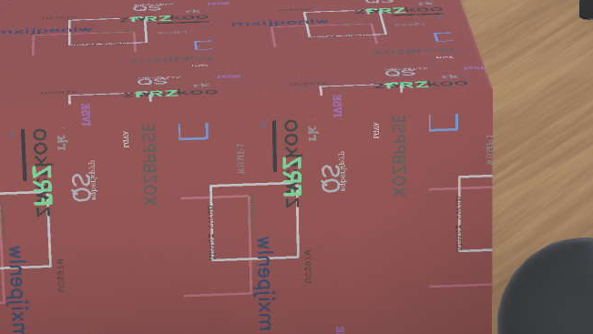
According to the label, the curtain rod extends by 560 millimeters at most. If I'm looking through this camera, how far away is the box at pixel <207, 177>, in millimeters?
Around 816 millimeters
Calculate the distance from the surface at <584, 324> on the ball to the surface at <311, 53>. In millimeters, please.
Around 105 millimeters
